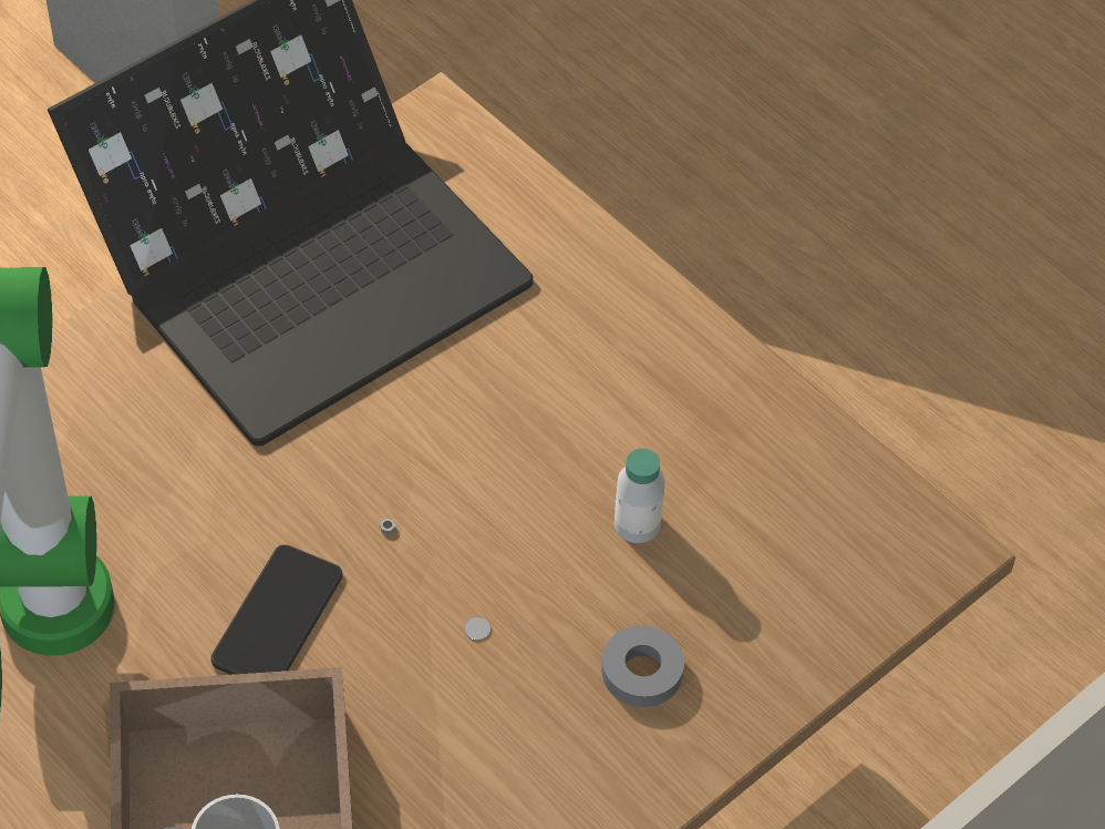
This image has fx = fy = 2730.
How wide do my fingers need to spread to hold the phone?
approx. 0.07 m
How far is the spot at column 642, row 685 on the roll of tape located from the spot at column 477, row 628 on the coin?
approx. 0.16 m
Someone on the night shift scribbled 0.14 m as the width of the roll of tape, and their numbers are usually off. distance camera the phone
approx. 2.46 m
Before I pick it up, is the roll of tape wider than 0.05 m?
yep
